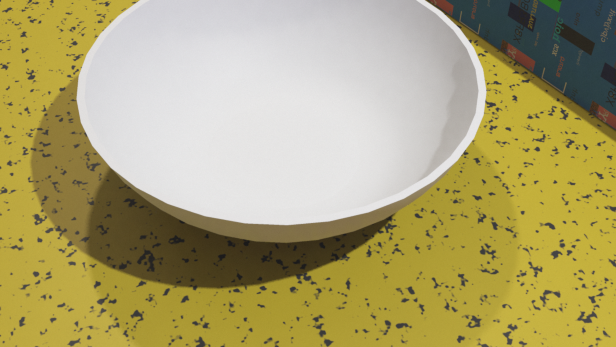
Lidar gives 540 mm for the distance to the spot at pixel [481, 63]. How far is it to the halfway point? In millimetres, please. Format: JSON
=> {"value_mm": 270}
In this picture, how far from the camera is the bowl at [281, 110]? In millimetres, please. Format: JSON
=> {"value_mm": 499}
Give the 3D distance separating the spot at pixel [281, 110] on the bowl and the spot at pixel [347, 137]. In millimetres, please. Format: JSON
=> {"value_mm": 44}
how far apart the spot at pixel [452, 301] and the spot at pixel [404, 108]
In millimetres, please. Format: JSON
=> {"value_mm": 121}
